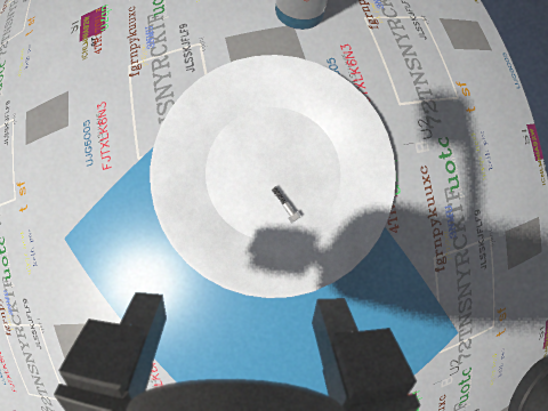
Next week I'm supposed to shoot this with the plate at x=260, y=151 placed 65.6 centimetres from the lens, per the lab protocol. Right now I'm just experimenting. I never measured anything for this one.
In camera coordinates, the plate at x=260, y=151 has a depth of 21.3 centimetres.
